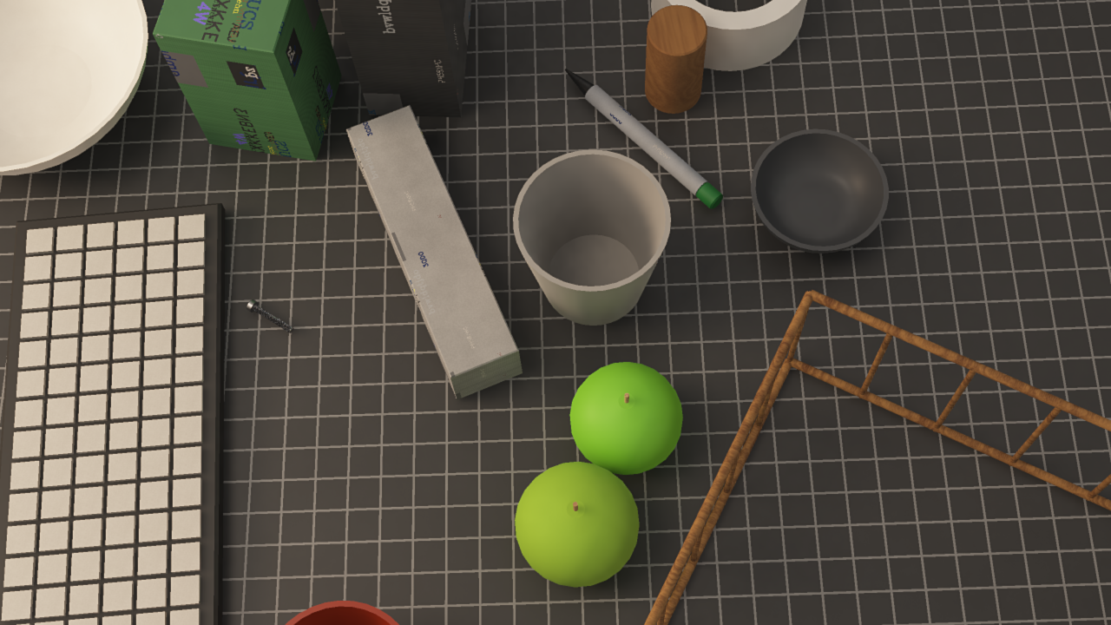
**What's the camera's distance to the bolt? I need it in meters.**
0.893 m

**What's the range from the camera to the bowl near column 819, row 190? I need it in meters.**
0.914 m

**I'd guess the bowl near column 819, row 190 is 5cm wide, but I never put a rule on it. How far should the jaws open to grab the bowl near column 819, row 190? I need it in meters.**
0.083 m

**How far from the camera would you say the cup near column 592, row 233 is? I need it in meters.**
0.906 m

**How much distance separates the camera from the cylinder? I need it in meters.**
0.883 m

